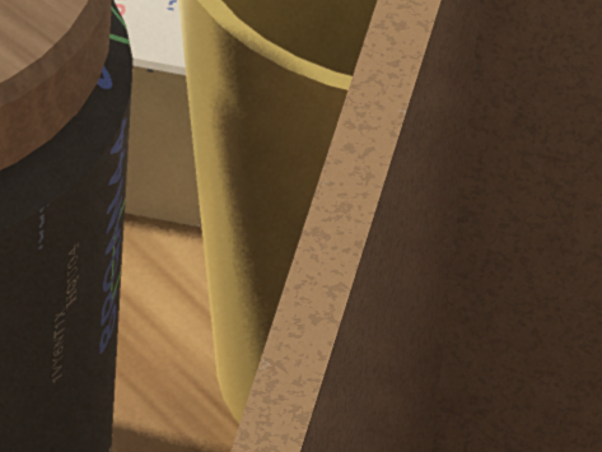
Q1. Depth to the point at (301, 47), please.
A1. Approx. 858mm

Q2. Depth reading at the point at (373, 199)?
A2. Approx. 643mm

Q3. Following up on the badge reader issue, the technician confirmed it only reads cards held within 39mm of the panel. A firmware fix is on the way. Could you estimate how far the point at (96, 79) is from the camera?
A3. Approx. 760mm

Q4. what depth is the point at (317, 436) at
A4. Approx. 626mm

